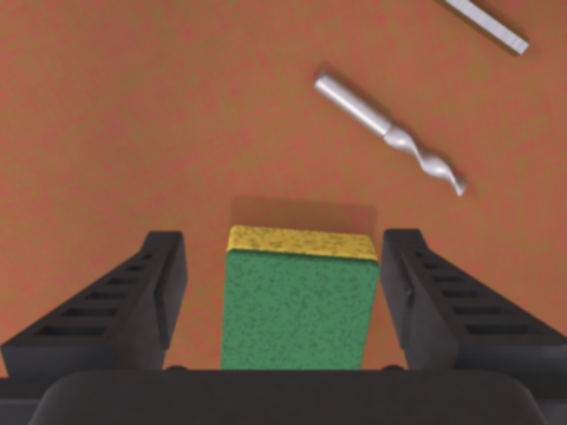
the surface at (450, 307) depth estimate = 0.101 m
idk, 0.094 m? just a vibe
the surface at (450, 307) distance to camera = 0.101 m
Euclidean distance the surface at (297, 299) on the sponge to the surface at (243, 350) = 0.04 m
